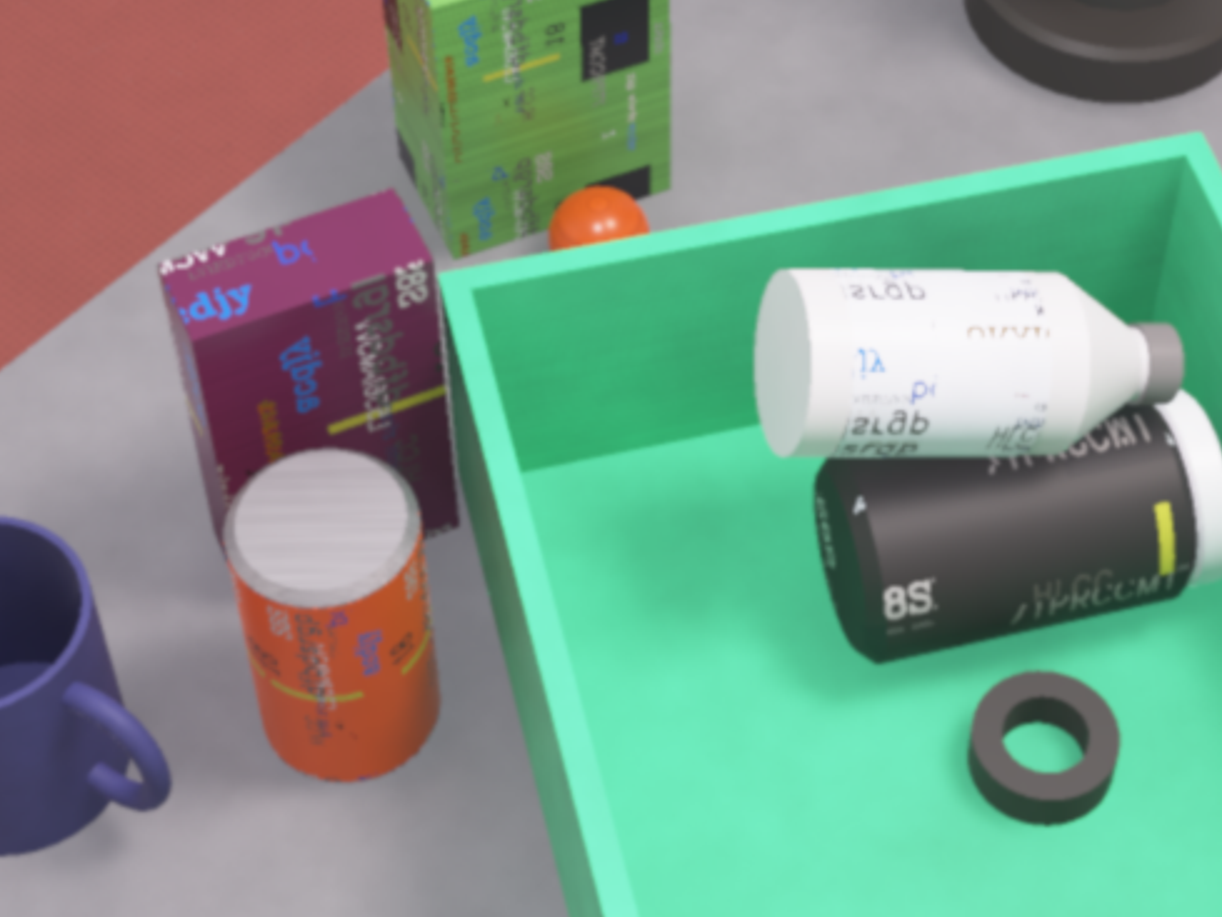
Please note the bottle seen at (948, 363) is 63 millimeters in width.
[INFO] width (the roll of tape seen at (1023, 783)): 54 millimeters
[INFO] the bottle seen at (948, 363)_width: 63 millimeters
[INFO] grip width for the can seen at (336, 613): 63 millimeters
